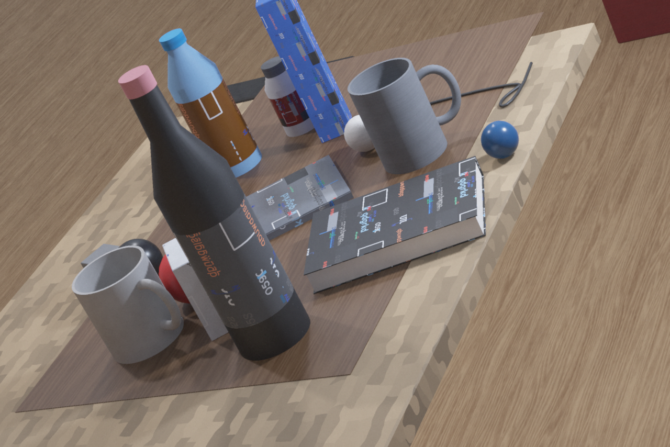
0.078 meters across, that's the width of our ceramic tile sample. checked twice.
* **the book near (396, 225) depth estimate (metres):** 1.54
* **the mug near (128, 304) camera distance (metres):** 1.55
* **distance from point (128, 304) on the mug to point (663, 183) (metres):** 1.91
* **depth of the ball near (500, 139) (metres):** 1.59
